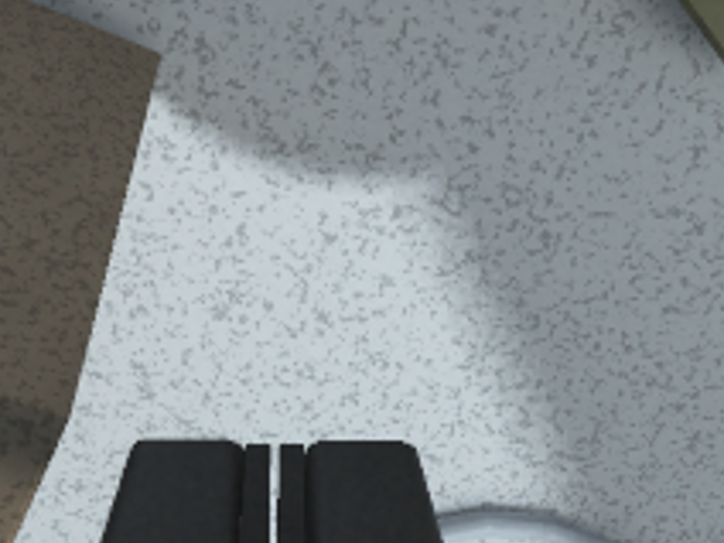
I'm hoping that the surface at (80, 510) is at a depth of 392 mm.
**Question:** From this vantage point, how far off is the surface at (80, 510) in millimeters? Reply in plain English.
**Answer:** Seen from the camera, the surface at (80, 510) lies at a depth of 212 mm.

